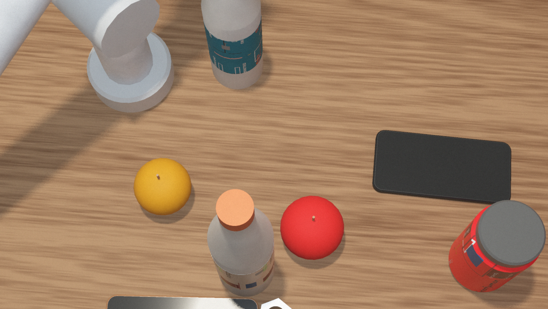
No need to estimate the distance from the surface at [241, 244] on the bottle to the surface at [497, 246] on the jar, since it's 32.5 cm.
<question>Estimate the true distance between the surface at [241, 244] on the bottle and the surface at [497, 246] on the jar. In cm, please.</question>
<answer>Straight line: 32.5 cm.</answer>
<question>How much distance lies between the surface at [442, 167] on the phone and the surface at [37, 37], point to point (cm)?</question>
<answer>I get 68.8 cm.</answer>
